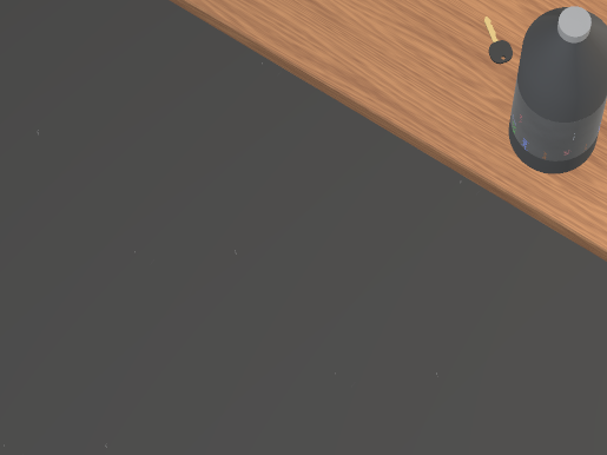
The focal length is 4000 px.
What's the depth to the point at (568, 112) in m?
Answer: Roughly 3.76 m.
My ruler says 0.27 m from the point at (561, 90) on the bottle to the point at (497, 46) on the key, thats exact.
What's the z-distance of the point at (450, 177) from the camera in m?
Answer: 4.61 m from the camera.
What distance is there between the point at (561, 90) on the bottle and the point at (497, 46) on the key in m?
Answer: No need to estimate: it's 0.27 m.
